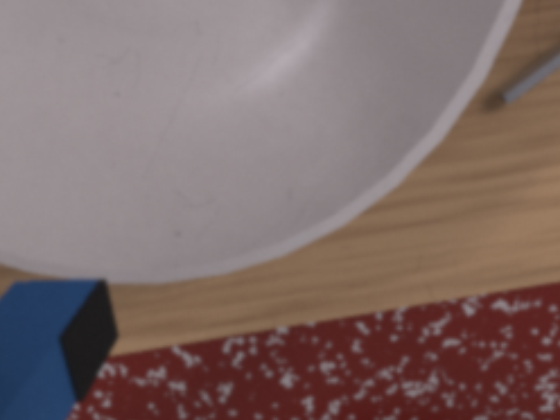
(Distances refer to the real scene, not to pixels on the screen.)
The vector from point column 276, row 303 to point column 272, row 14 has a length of 8.3 cm.
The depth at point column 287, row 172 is 13.3 cm.
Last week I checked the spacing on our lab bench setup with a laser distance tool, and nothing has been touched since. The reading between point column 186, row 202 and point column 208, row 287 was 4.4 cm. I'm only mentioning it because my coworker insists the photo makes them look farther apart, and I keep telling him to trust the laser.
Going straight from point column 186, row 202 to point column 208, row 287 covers 4.4 cm.
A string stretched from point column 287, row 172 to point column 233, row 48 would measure 3.5 cm.
